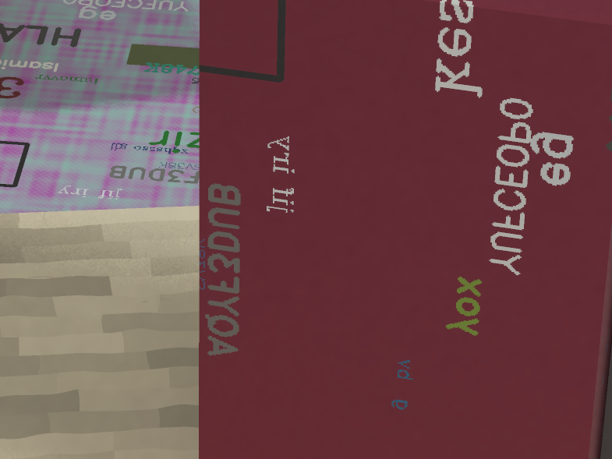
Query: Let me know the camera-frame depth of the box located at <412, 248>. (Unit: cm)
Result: about 65.3 cm
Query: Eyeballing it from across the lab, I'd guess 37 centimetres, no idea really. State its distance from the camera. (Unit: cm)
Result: about 65.3 cm
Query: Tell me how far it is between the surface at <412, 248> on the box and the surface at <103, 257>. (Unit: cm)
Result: about 18.7 cm
